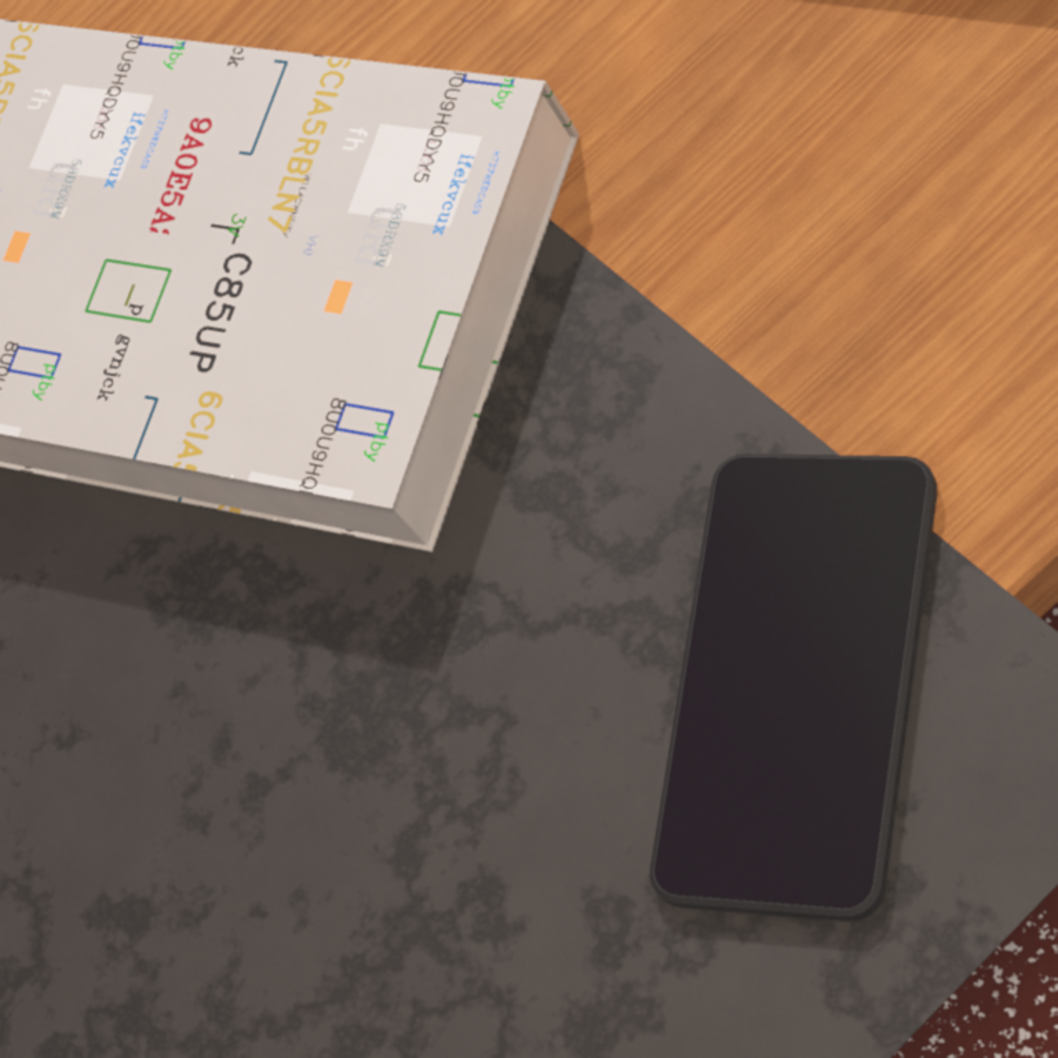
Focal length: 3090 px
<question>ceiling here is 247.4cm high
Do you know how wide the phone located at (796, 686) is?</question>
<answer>about 7cm</answer>
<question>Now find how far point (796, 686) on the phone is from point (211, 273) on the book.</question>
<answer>about 24.7cm</answer>
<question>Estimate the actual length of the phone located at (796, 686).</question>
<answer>about 14.5cm</answer>
